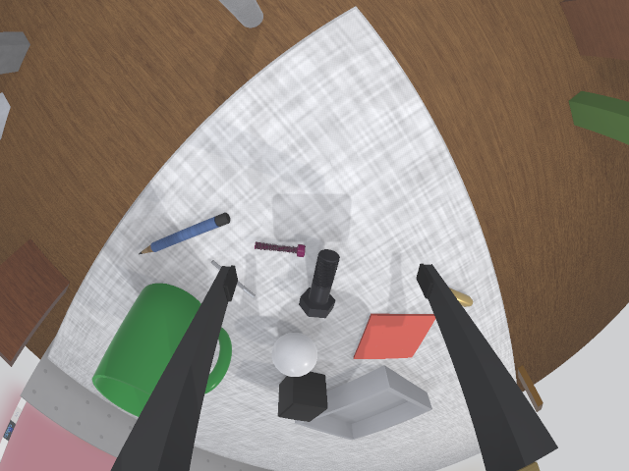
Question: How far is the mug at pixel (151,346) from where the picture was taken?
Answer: 16 cm

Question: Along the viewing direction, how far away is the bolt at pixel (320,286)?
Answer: 19.6 cm

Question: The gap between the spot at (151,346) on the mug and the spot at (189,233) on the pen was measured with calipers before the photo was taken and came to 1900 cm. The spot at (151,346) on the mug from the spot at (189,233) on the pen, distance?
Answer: It looks closer to 9 cm, so I'd double-check that 1900 cm.

